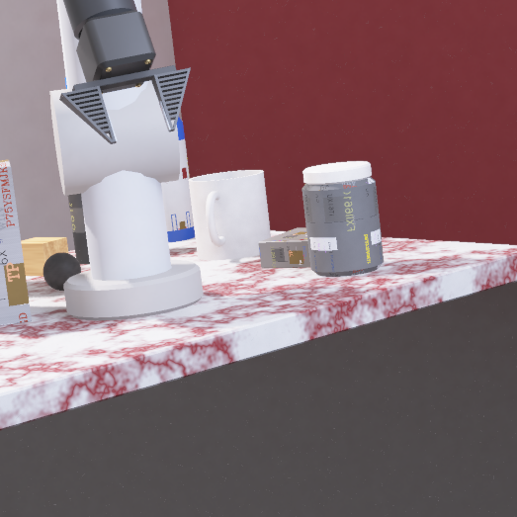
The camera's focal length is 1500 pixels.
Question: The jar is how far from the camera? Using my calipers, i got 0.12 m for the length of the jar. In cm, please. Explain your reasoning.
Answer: Physical span = 12.0 cm (given)
Edges: (336, 163), (348, 274)
Span in the image = sqrt((348 - 336)^2 + (274 - 163)^2) = 112 px
Depth = focal length * physical span / span in the image = 1500 * 12.0 / 112 = 160.7 cm
